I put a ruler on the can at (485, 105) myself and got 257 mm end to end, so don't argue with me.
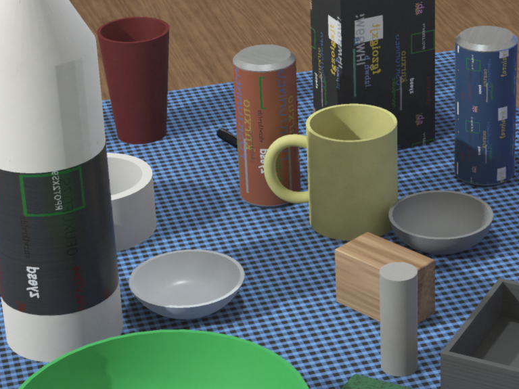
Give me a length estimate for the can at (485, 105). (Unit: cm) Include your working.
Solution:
Real span ≈ 25.7 cm (your figure)
So the length is 25.7 cm.
